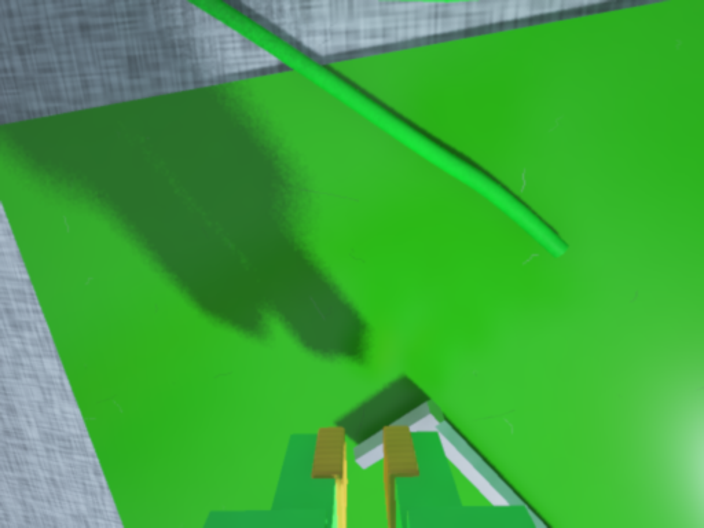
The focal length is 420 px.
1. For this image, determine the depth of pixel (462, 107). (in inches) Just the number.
4.2
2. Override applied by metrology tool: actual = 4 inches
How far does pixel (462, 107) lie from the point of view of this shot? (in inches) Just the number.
4
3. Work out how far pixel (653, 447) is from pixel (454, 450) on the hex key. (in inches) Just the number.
2.1
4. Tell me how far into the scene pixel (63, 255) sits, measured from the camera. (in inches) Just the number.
5.8
